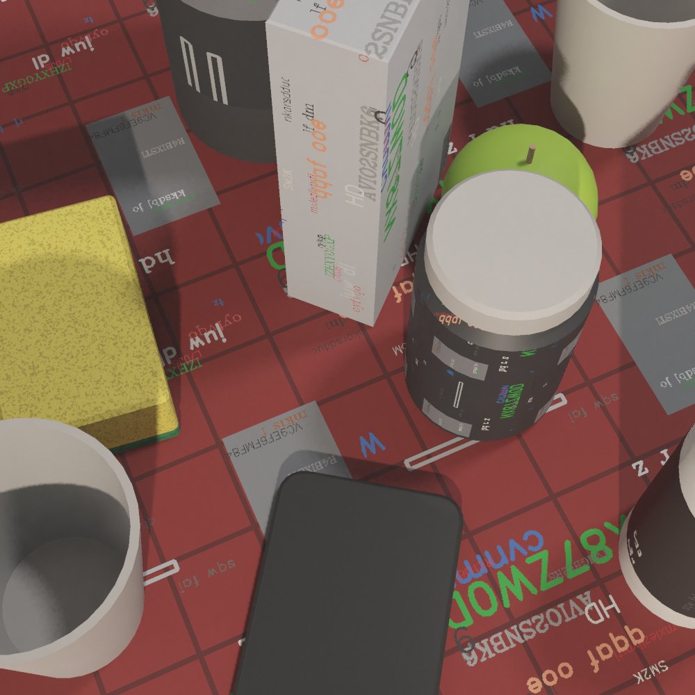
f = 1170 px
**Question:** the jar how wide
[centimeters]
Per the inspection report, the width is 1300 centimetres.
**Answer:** 1300 centimetres can't be right. It looks like about 6.2 centimetres.

